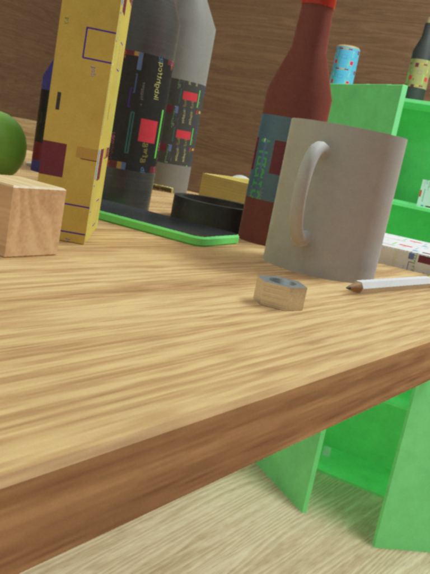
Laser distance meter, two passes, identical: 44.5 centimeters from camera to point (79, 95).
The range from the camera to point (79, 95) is 44.5 centimeters.
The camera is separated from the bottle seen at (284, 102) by 61 centimeters.
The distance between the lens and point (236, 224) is 67.6 centimeters.
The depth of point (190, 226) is 60.5 centimeters.
